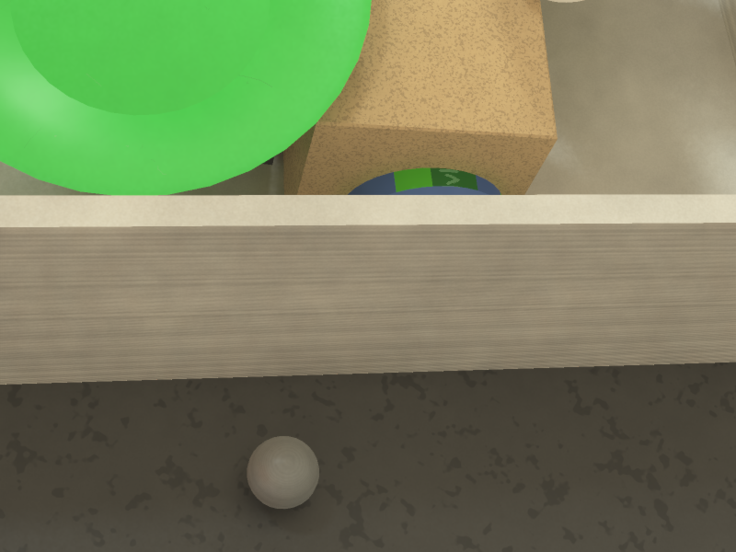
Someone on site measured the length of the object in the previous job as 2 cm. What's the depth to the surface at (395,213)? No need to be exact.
38 cm.
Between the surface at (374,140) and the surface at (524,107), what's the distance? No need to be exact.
5 cm.
